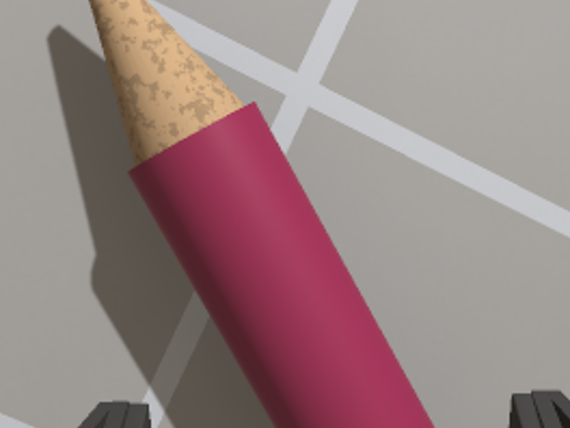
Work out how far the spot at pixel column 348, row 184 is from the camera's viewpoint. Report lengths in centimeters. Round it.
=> approx. 13 cm
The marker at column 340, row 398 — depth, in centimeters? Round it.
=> approx. 12 cm
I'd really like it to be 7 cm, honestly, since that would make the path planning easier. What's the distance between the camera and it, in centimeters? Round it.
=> approx. 12 cm
